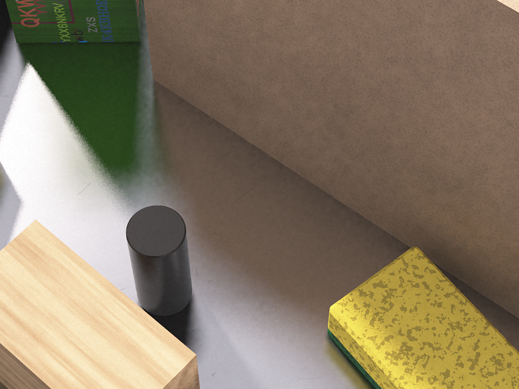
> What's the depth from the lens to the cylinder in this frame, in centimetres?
About 63.4 cm.
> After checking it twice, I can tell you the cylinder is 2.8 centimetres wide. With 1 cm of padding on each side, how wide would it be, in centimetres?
4.8 cm.
